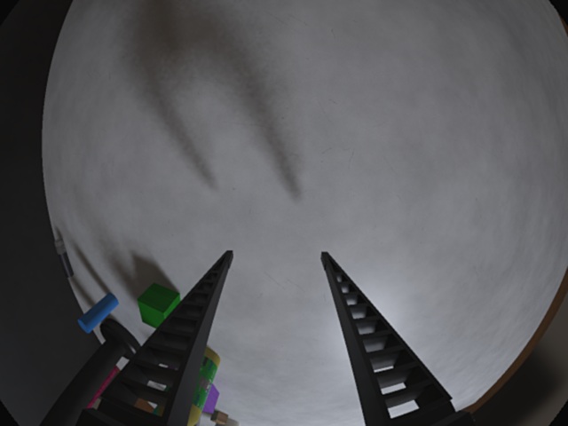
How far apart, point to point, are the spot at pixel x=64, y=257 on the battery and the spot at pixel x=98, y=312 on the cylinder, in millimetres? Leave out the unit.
128

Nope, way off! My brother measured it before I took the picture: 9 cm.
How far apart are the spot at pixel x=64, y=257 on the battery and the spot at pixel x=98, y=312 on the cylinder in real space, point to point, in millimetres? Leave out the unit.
90

